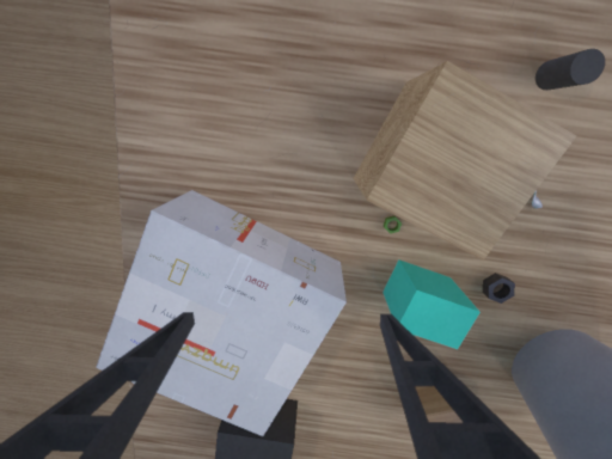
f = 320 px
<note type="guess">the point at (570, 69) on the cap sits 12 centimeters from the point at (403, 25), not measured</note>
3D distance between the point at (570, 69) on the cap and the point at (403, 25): 8.2 centimeters
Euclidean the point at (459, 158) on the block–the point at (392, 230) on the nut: 7.6 centimeters
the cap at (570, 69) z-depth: 14.8 centimeters
